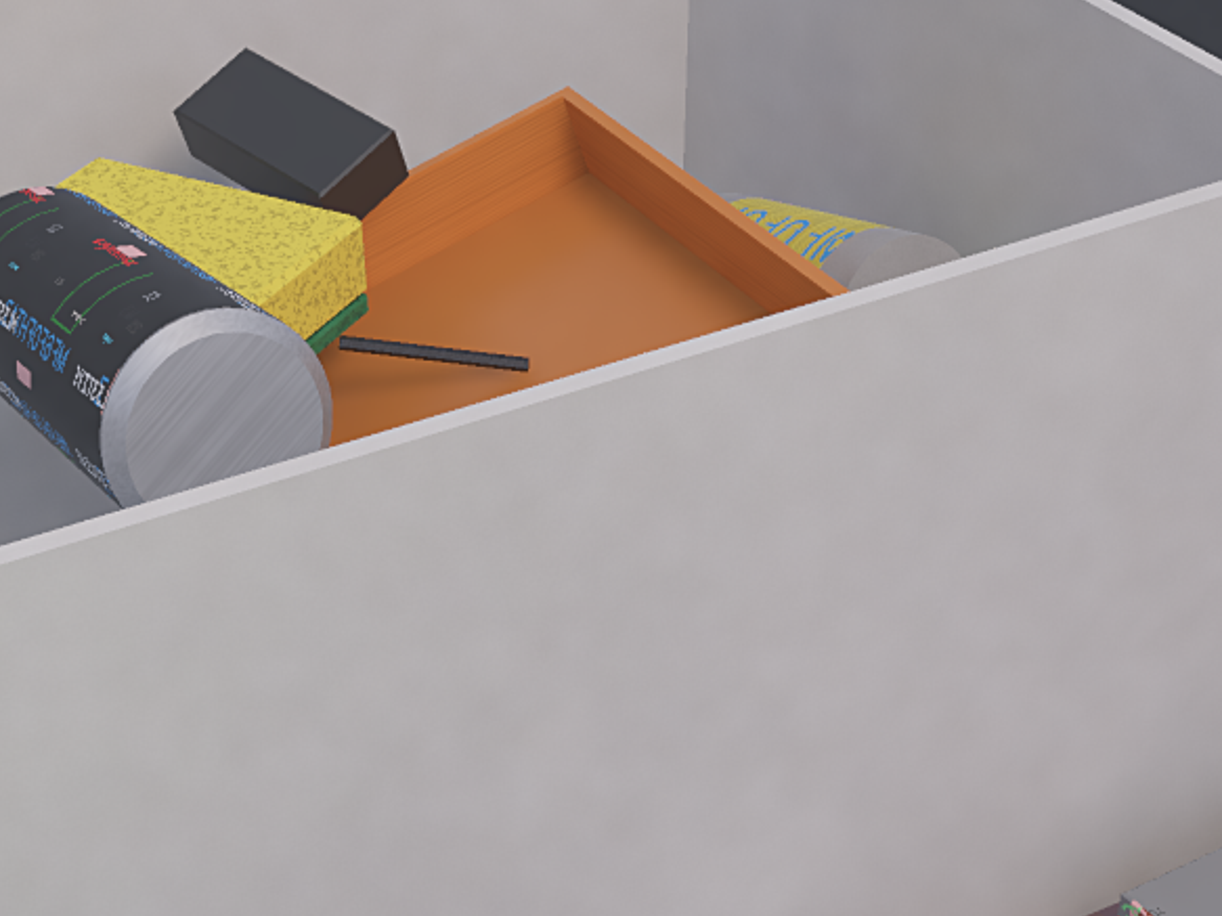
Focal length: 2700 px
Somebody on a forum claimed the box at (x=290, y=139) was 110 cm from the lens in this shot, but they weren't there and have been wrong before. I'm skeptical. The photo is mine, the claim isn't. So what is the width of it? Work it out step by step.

Distance: about 76.4 cm
Edge pixels: (263, 193), (320, 90)
Size in the image = sqrt((320 - 263)^2 + (193 - 90)^2) = 118 px
Physical size = distance * size in the image / focal length = 76.4 * 118 / 2700 = 3.3 cm
